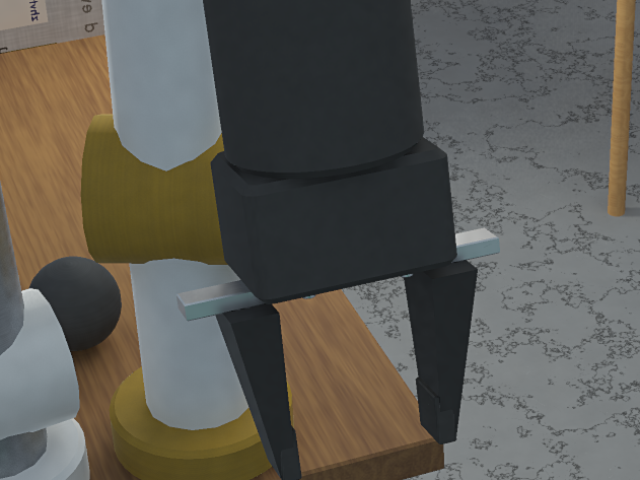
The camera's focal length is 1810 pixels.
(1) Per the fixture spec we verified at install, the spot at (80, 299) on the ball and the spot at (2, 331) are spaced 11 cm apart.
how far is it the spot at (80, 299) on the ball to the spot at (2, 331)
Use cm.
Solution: 11 cm
